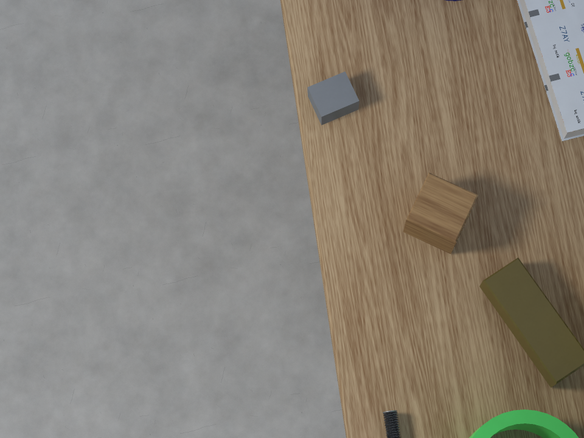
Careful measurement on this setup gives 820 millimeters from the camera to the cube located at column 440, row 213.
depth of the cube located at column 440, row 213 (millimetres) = 820
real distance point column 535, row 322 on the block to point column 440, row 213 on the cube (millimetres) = 91
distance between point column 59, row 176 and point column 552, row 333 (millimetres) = 932
